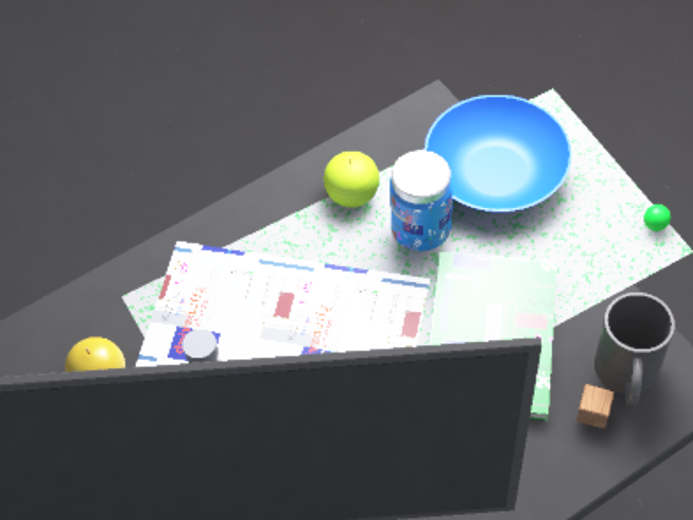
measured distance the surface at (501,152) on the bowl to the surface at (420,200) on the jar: 19.7 centimeters
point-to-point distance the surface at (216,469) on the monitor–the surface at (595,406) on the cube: 43.3 centimeters
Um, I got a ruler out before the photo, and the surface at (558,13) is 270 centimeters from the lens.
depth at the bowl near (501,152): 148.4 centimeters
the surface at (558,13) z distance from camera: 270 centimeters
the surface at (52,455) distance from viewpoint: 99.8 centimeters
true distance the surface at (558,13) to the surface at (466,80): 27.7 centimeters
